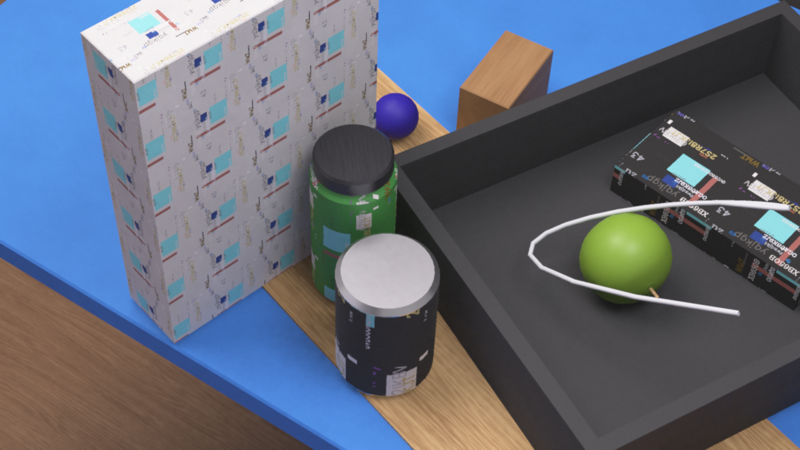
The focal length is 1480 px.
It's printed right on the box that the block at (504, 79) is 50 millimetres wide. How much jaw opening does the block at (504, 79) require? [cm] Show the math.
Actual size = 5.0 cm (as stated)
Answer: 5.0 cm
